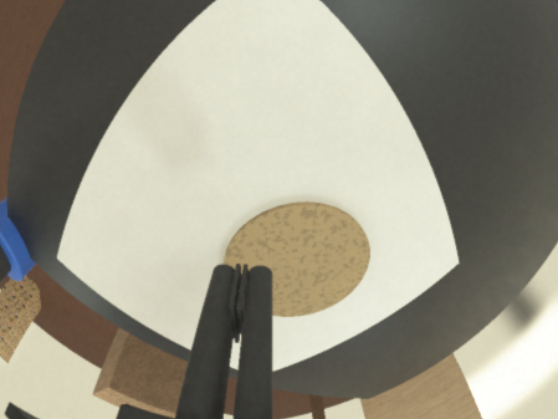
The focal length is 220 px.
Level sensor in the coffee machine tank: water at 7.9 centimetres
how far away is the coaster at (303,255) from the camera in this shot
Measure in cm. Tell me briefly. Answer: I'd estimate 13.5cm.
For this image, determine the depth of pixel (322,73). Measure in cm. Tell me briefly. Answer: Depth: 9.2cm.
